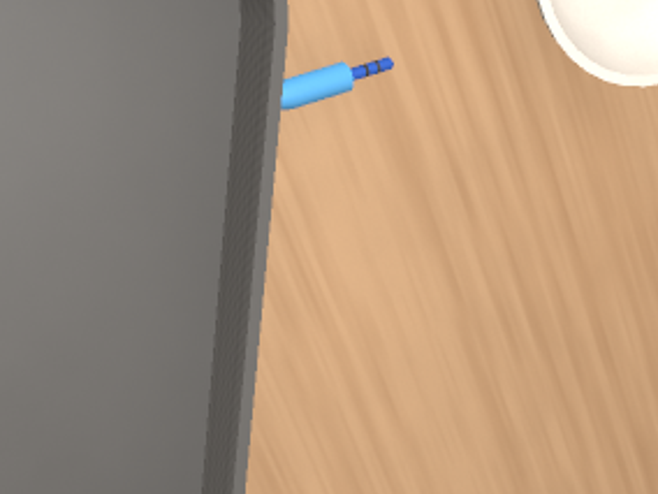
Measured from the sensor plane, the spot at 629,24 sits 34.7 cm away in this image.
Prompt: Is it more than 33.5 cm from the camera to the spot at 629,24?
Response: yes

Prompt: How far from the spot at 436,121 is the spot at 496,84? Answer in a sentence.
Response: It comes to 2.4 cm.

